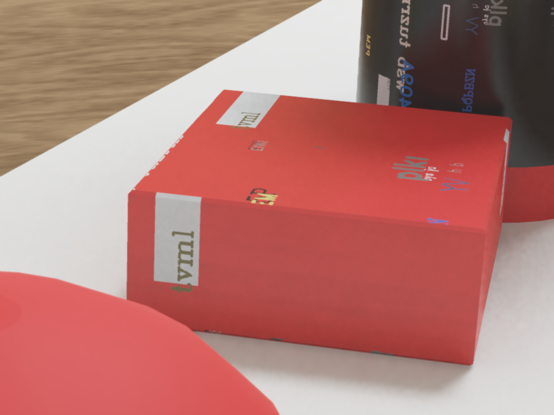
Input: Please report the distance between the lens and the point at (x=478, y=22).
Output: 39 cm
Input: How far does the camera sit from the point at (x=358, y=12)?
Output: 63 cm
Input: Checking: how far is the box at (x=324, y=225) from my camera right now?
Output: 32.1 cm
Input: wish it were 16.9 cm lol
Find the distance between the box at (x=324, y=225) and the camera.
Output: 32.1 cm
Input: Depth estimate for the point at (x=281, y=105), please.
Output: 39.2 cm
